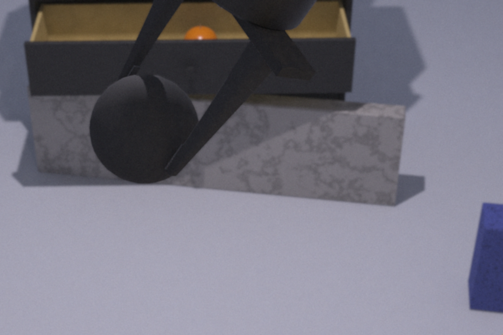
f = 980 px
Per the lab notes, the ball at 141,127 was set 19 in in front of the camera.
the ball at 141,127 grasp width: 1.9 in.
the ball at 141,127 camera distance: 19 in.
